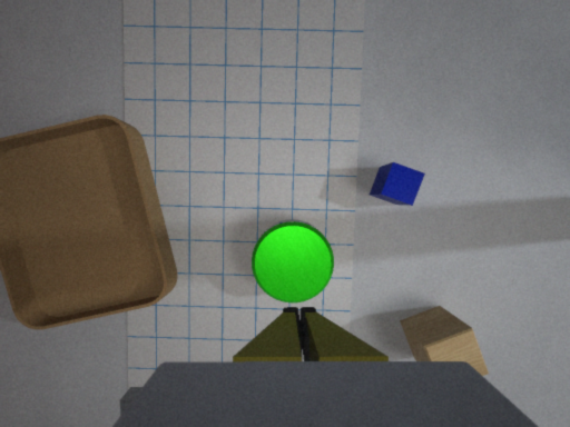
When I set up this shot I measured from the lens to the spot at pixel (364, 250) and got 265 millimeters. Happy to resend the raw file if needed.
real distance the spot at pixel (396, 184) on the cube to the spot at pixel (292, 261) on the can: 130 millimeters.
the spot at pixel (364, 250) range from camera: 265 millimeters.
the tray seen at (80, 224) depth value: 261 millimeters.
